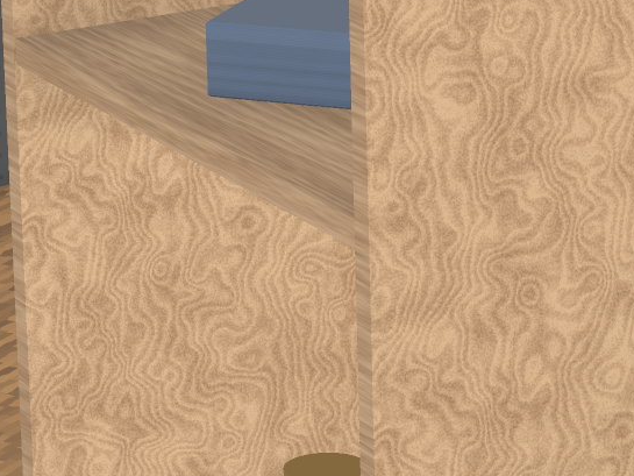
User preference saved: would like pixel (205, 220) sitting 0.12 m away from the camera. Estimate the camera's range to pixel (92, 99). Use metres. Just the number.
1.76

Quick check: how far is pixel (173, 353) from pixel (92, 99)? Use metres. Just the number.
0.15

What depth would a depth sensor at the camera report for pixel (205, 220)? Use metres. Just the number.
1.87

